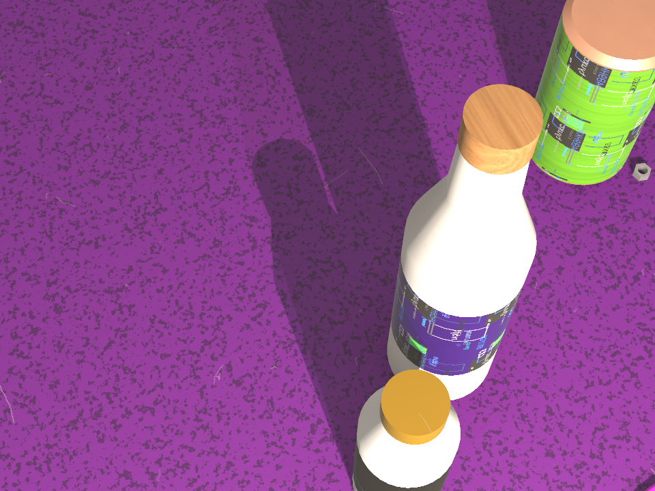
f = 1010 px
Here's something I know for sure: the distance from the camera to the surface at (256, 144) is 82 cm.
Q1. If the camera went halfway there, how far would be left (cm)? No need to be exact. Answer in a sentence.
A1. That comes to 41 cm.

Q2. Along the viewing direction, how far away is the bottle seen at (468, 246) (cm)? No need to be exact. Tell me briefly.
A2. 54 cm from the camera.

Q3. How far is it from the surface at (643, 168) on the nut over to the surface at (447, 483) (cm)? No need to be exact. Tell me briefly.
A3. 31 cm

